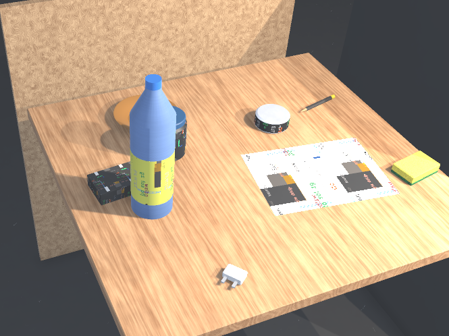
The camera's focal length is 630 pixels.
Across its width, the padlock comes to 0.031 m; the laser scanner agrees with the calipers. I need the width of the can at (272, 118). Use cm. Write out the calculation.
Depth ≈ 152.2 cm
Edges: (254, 118), (289, 118)
Size in pixels = 289 − 254 = 35 px
Real size = depth × size in pixels ÷ focal length = 152.2 × 35 ÷ 630 = 8.5 cm
